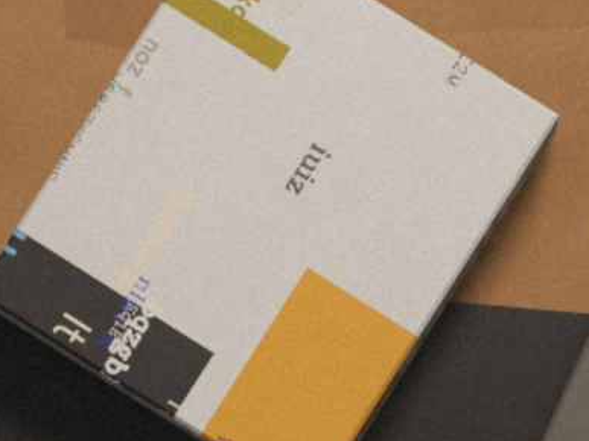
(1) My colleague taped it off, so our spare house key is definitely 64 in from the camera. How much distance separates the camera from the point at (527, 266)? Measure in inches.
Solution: about 34.4 in
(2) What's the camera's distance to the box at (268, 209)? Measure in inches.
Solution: about 33.4 in
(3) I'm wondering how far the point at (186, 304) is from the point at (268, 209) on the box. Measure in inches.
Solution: about 0.9 in
